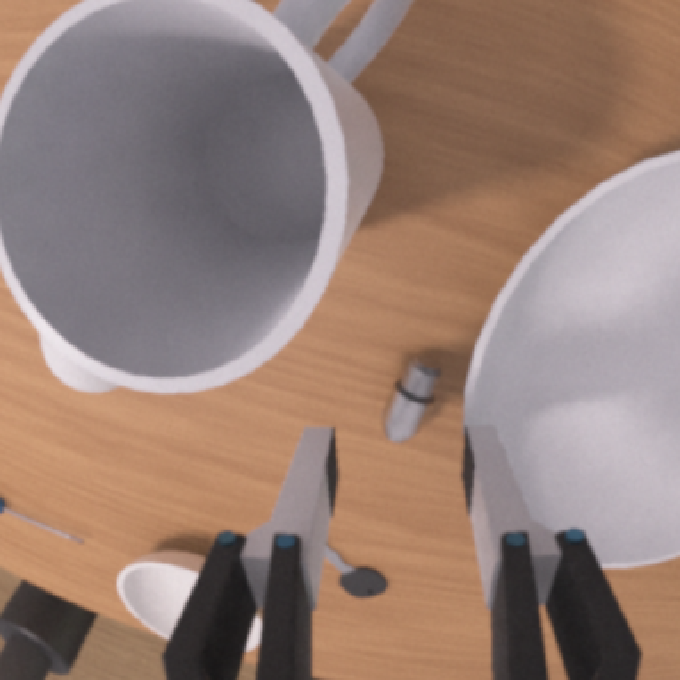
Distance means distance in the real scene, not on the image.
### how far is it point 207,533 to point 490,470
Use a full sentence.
Taking depth into account, point 207,533 and point 490,470 are 0.188 meters apart.

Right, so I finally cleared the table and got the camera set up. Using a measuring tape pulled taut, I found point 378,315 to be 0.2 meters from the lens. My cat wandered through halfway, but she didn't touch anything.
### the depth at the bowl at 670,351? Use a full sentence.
The z-distance from the camera to the bowl at 670,351 is 0.184 meters.

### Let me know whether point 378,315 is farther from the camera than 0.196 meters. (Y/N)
Y.

